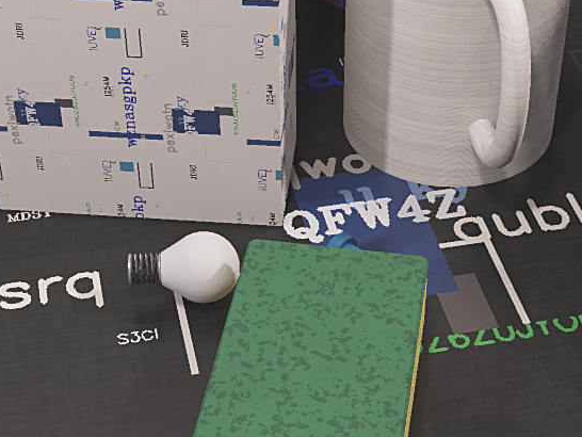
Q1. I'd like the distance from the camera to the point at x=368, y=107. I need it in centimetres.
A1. I'd estimate 57.7 centimeters.

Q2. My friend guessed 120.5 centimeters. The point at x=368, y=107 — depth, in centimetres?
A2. 57.7 centimeters or so.

